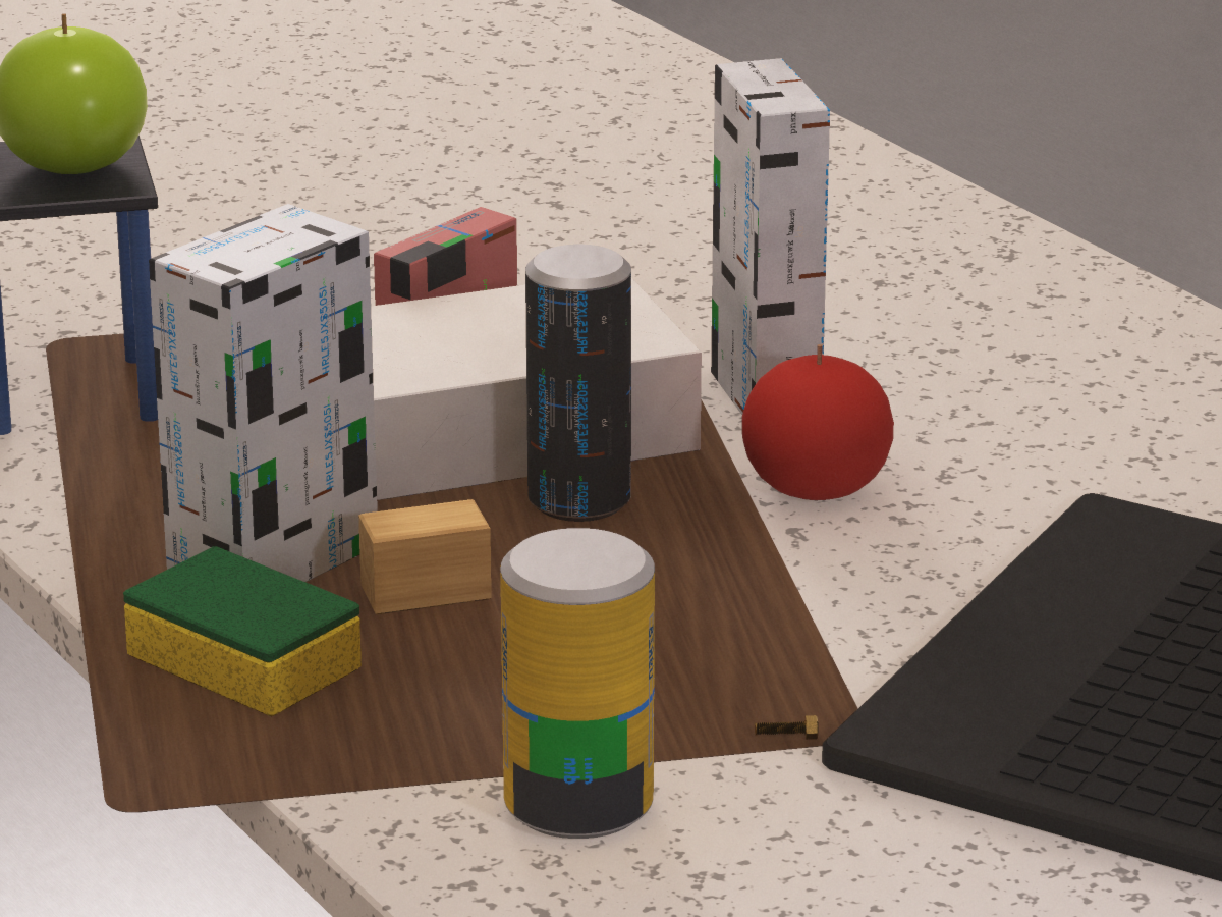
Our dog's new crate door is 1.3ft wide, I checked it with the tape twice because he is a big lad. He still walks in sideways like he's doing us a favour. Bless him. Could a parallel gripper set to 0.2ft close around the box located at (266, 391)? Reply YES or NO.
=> NO
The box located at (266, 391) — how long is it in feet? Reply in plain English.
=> The span of the box located at (266, 391) along its longest direction is 0.6ft.
